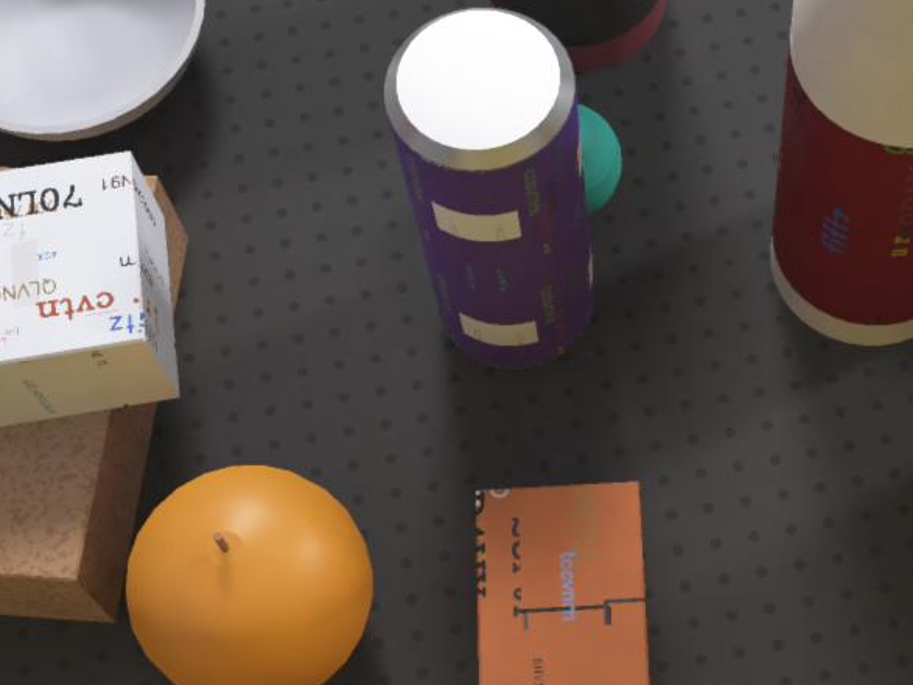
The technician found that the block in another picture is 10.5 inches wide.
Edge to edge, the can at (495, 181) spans 2 inches.
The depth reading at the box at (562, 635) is 21.5 inches.
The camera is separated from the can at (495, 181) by 20 inches.
